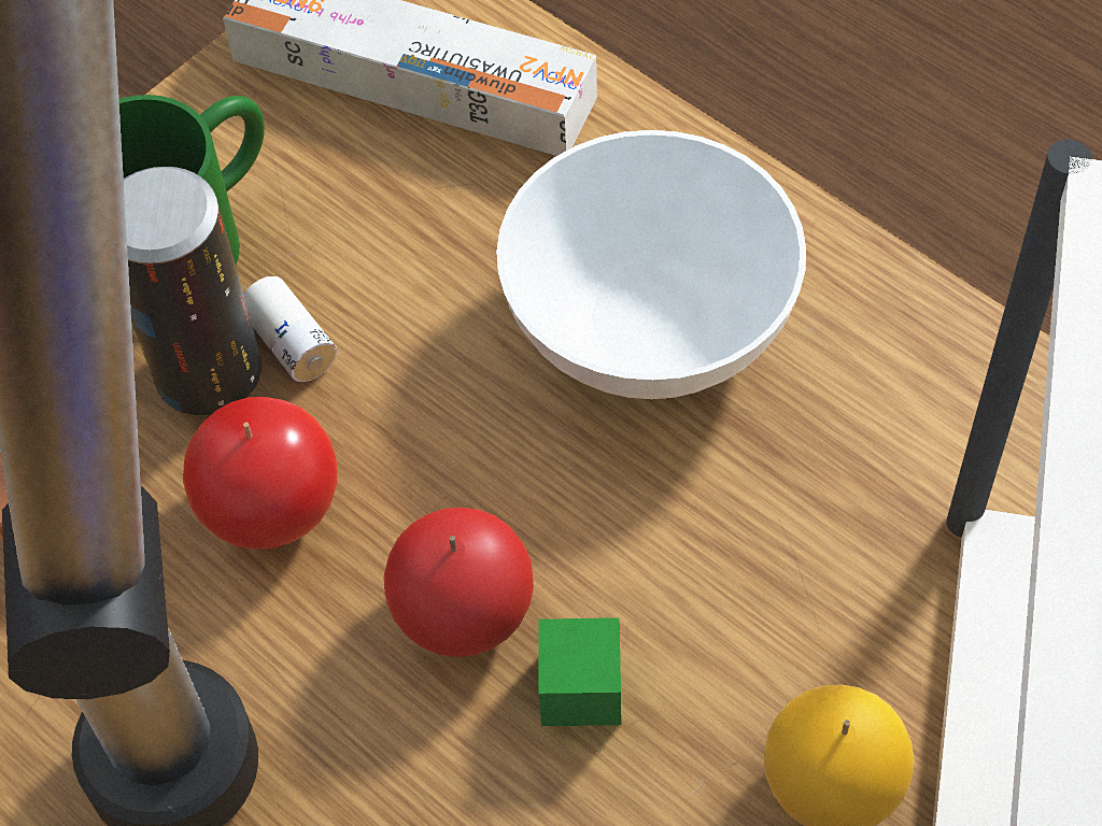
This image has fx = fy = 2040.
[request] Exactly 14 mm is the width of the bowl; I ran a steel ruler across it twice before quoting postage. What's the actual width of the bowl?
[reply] About 14.4 centimetres, going by the photo. Is 14 mm a typo?
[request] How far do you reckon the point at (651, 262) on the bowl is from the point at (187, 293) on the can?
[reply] 24.5 centimetres
